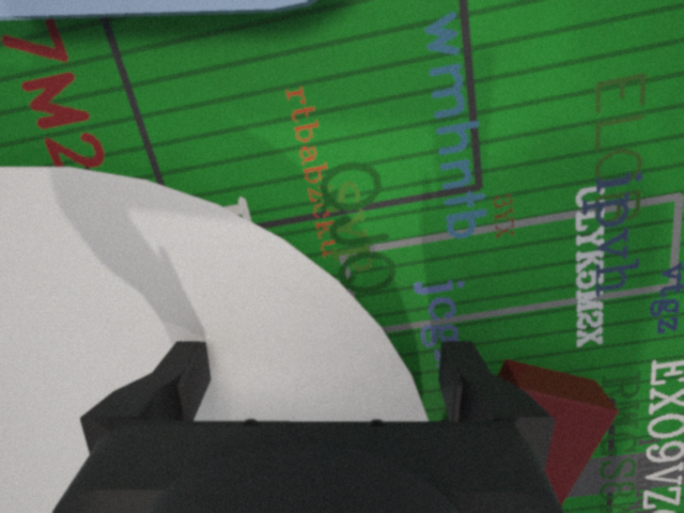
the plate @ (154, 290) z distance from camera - 0.168 m
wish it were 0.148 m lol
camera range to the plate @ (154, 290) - 0.168 m
